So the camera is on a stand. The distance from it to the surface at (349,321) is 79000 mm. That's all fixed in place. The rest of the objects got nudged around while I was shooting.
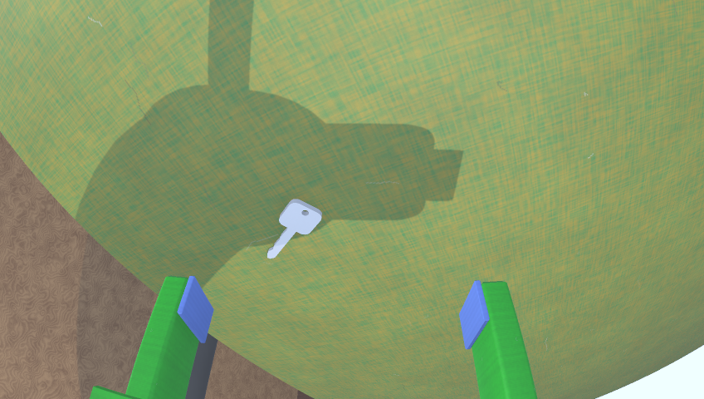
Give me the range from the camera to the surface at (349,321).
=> About 264 mm, going by the photo. Is 79000 mm a typo?
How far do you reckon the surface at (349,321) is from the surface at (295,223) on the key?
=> about 116 mm
